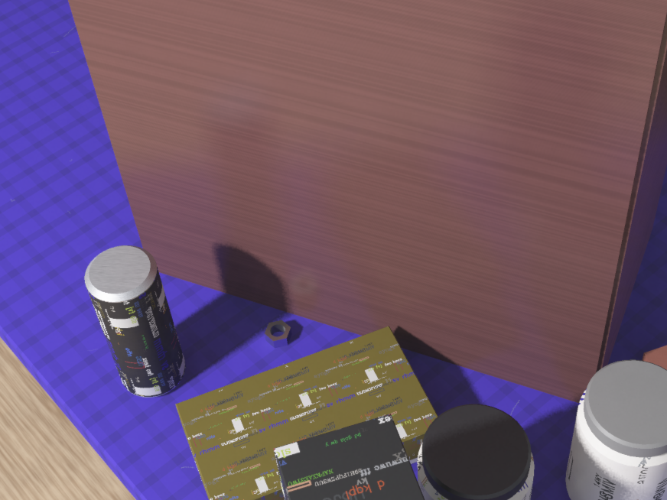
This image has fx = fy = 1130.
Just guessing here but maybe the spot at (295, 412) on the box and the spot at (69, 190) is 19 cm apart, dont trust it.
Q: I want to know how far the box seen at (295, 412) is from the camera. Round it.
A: Approx. 85 cm
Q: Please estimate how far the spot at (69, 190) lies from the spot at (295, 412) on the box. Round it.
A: Approx. 36 cm
